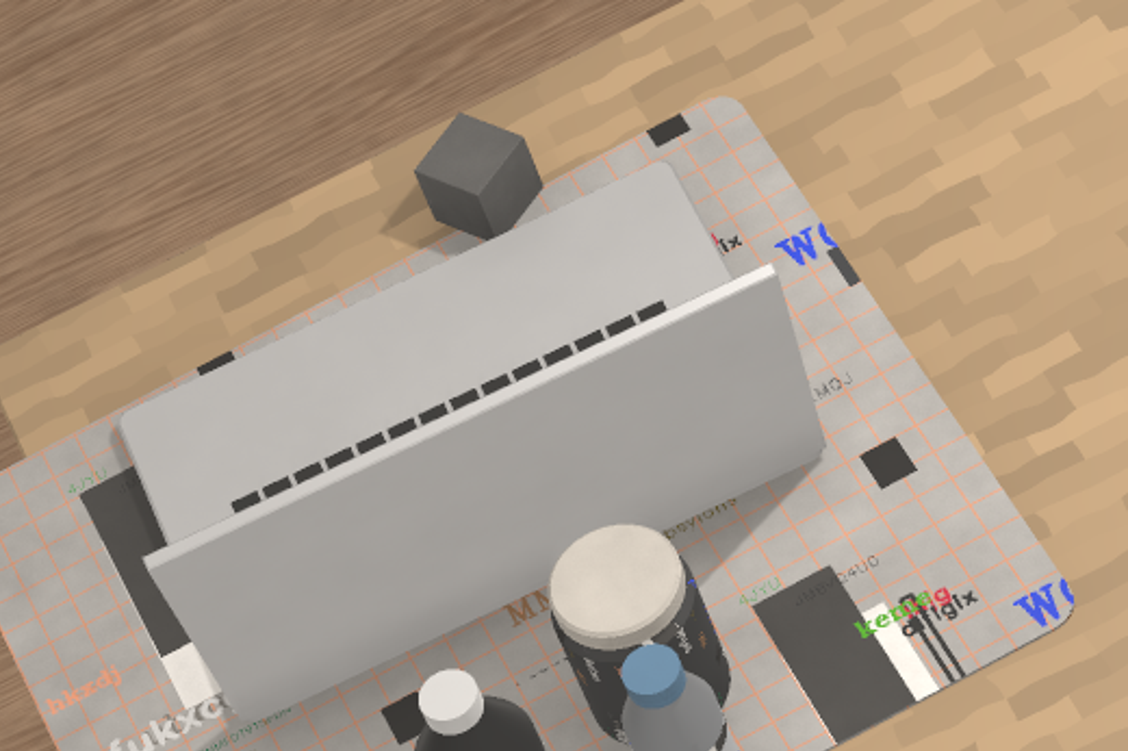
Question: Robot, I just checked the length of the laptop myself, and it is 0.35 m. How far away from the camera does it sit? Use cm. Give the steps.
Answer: Physical size = 35.0 cm, as given
Endpoints: (158, 582), (780, 289)
Size in pixels = sqrt((780 - 158)^2 + (582 - 289)^2) = 688 px
Focal length ≈ 4980 px
Distance from the camera = focal length * physical size / size in pixels = 4980 * 35.0 / 688 = 253.3 cm
